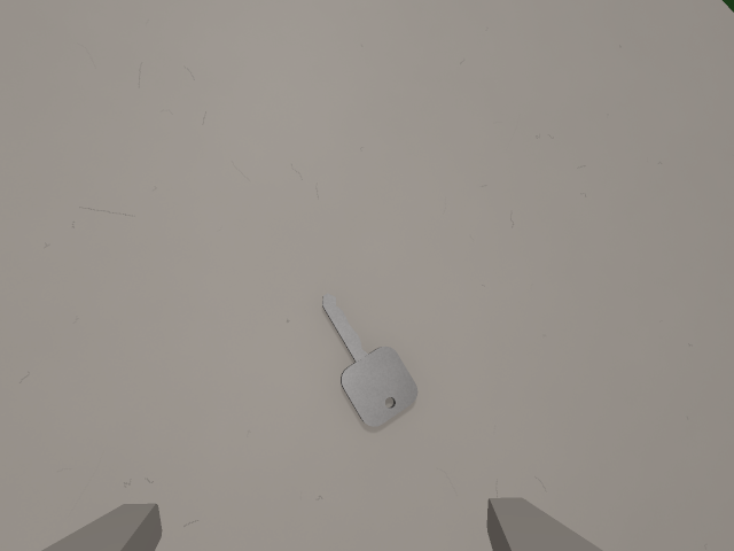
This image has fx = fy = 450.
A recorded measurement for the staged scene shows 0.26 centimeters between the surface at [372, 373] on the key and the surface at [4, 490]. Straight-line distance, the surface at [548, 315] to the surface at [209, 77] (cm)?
17.2 centimeters
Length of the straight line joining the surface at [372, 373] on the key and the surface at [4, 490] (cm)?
Roughly 12.4 centimeters. The 0.26 centimeters figure must have the wrong number or unit.
